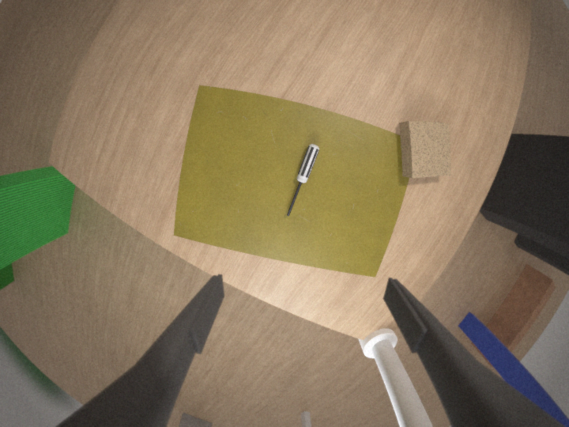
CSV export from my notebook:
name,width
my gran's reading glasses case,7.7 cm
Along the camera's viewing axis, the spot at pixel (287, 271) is 43.1 cm out.
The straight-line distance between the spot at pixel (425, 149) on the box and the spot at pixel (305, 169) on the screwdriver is 21.5 cm.
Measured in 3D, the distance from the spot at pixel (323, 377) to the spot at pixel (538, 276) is 195.2 cm.
